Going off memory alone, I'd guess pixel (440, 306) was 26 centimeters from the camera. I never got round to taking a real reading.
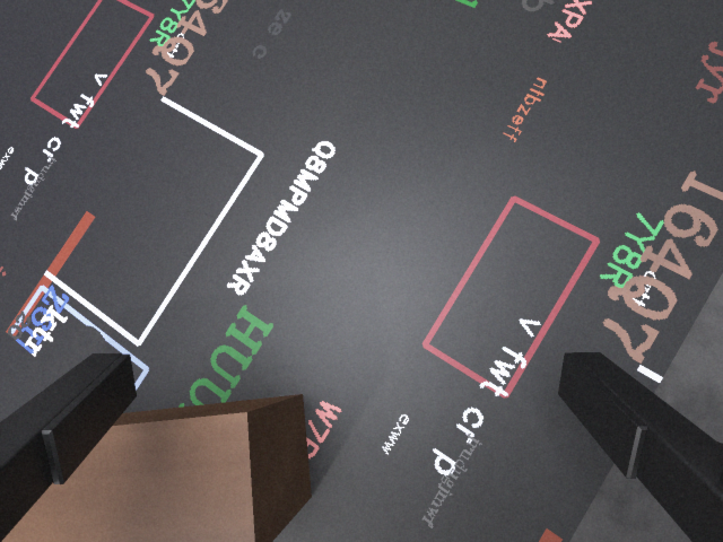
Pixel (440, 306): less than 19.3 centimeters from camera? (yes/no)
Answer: Yes
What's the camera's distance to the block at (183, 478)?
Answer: 9.8 centimeters
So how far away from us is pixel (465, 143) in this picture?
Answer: 14.3 centimeters
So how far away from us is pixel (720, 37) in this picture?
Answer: 13.5 centimeters
